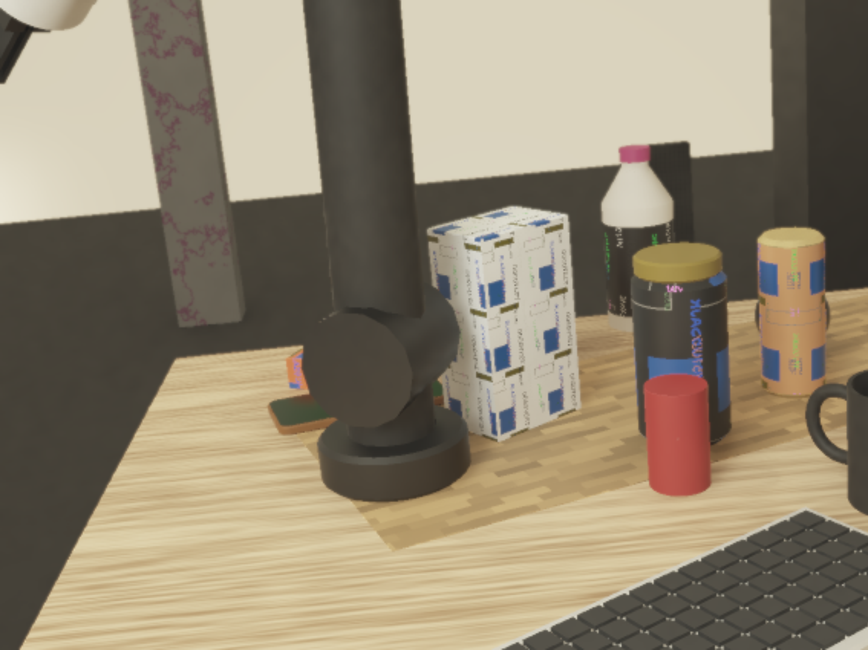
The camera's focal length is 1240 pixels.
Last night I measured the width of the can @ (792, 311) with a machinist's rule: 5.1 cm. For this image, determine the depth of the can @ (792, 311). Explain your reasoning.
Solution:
Real size = 5.1 cm, as given
Edges: (760, 313), (824, 312)
Size in the image = √((824 - 760)² + (313 - 312)²) = 64 px
Distance from the camera = focal length × real size / size in the image = 1240 × 5.1 / 64 = 98.8 cm
